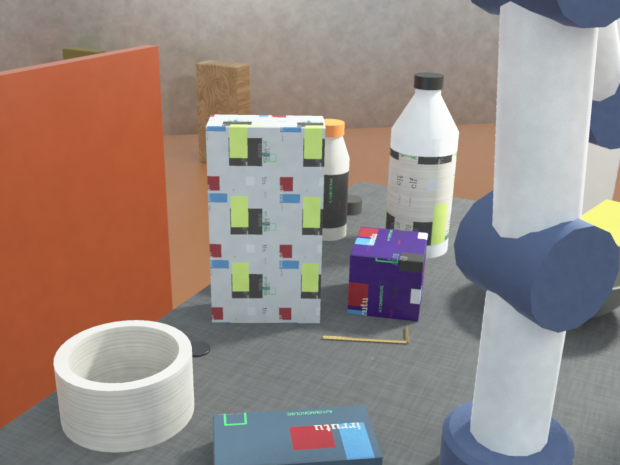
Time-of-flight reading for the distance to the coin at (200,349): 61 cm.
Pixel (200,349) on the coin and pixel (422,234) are 23.6 cm apart.
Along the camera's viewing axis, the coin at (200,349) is 61 cm out.
